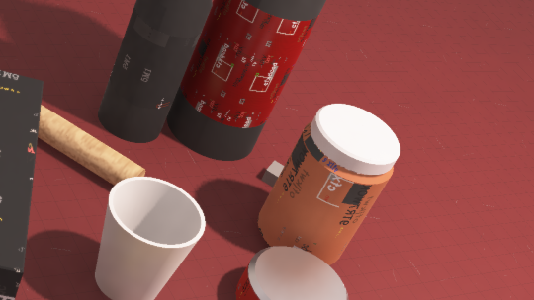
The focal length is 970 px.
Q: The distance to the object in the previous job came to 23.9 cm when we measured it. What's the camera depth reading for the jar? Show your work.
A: Actual size ≈ 12.5 cm
Edges: (296, 247), (368, 112)
Apparent size = sqrt((368 - 296)^2 + (247 - 112)^2) = 153 px
Distance from the camera = focal length * actual size / apparent size = 970 * 12.5 / 153 = 79.2 cm
